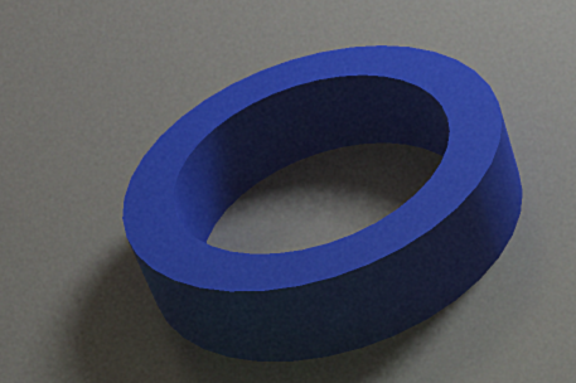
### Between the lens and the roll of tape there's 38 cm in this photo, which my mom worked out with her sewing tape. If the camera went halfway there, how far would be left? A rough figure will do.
19 cm

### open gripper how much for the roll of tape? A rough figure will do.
8 cm

